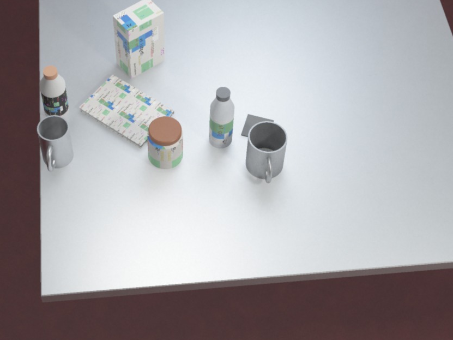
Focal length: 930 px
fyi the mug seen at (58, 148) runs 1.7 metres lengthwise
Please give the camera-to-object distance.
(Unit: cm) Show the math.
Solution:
1.7 metres can't be right, so I'll go by the picture.
Physical span: about 11.4 cm
Edges: (50, 115), (61, 167)
Apparent span = sqrt((61 - 50)^2 + (167 - 115)^2) = 53 px
Distance from the camera = focal length * physical span / apparent span = 930 * 11.4 / 53 = 200.0 cm
